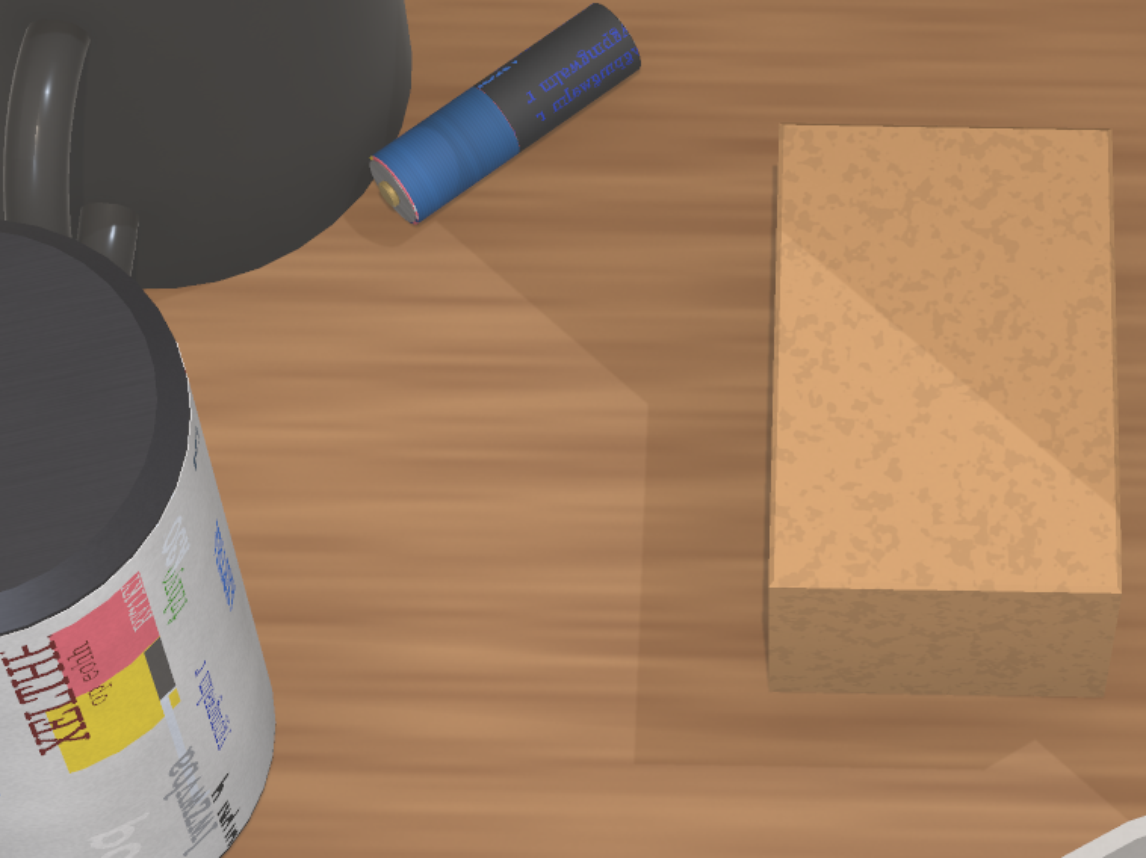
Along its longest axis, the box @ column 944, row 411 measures 9.3cm.
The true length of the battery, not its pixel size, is 5.2cm.
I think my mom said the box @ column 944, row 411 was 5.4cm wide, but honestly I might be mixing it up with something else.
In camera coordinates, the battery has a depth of 73cm.
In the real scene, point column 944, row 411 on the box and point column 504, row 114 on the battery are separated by 10.8cm, point to point.
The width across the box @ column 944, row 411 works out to 5.5cm.
